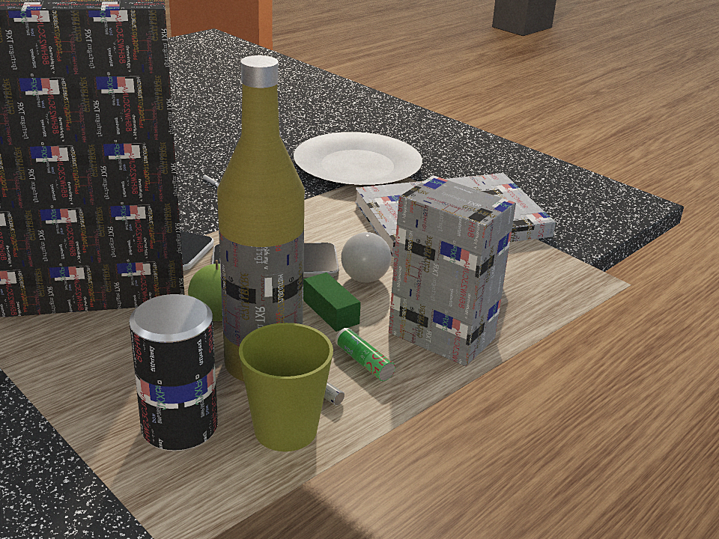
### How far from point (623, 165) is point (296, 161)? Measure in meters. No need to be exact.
1.85 m or so.

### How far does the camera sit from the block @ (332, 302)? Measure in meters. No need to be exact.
Around 0.91 m.

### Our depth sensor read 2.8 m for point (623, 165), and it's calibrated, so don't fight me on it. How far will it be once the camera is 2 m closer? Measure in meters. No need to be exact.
That would be 0.8 m.

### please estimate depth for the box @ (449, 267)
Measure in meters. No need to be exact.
That's 0.82 m.

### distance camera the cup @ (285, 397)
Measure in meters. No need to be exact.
It's 0.71 m away.

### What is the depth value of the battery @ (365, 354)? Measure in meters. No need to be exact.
The depth is 0.84 m.

